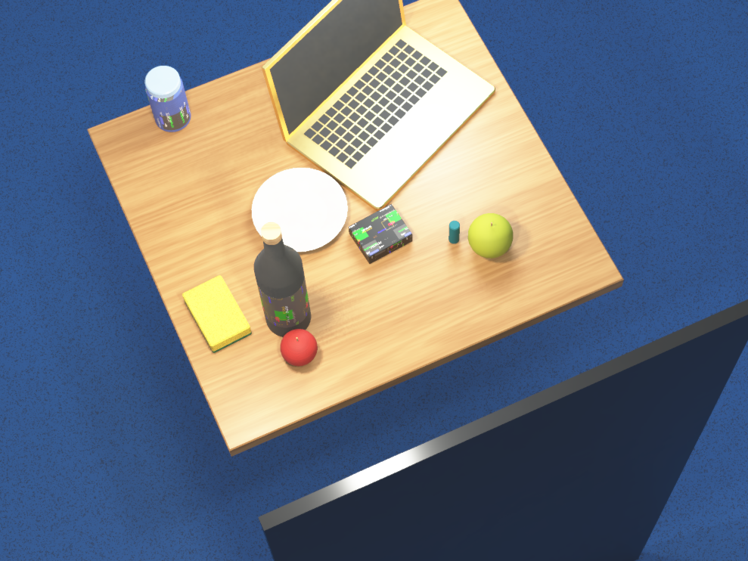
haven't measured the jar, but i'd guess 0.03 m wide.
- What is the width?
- 0.06 m
